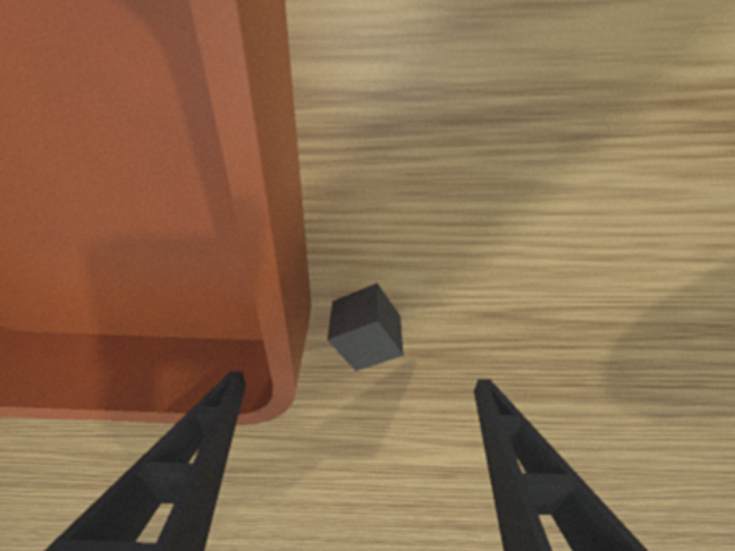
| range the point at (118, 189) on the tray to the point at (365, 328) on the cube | 76 mm. |
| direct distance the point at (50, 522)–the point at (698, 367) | 411 mm. |
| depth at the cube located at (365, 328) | 107 mm. |
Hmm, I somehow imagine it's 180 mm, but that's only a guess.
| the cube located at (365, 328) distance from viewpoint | 107 mm. |
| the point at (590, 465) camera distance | 196 mm. |
